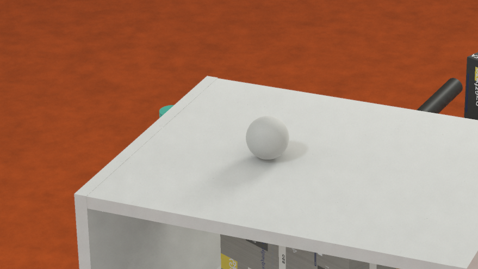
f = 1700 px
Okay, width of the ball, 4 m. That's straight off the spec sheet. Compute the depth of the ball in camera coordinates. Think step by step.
4 m can't be right, so I'll go by the picture.
Real size ~ 3.9 cm
Endpoints: (246, 137), (289, 137)
Size in pixels = 289 - 246 = 43 px
Depth = focal length * real size / size in pixels = 1700 * 3.9 / 43 = 154.2 cm
